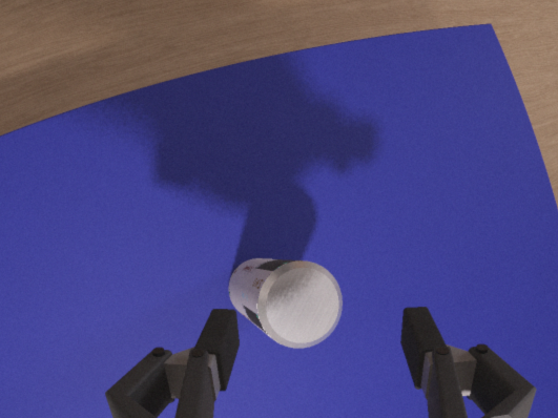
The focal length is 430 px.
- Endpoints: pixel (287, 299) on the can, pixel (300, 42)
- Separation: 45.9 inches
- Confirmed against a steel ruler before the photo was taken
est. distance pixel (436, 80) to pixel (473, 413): 16 inches
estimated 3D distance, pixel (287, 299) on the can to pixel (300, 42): 45.9 inches
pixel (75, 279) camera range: 13.8 inches
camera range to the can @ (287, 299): 10.1 inches
